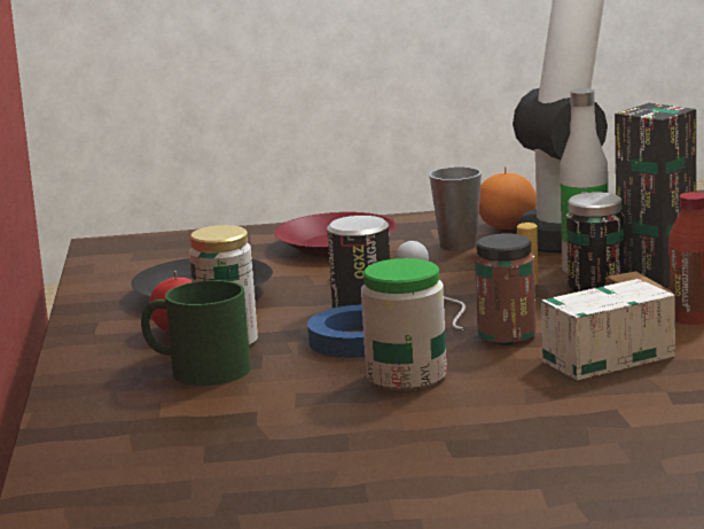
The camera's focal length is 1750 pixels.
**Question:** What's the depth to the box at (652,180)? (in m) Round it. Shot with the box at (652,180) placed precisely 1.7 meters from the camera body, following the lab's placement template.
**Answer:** 1.7 meters.

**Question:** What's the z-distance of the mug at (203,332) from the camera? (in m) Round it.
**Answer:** 1.5 meters.

